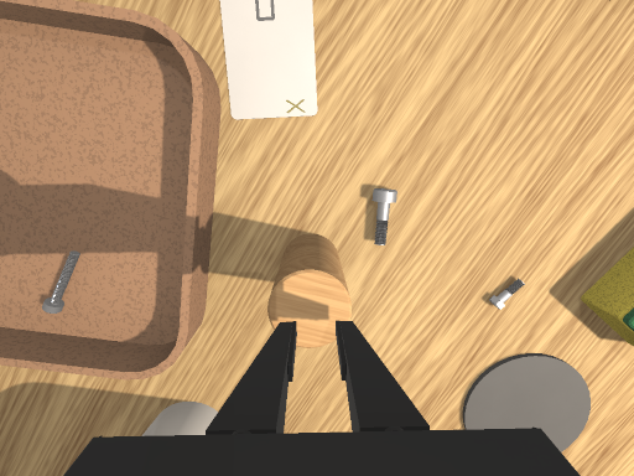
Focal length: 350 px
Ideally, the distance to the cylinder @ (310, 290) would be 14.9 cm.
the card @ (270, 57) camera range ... 20.9 cm
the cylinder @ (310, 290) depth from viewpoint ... 15.6 cm
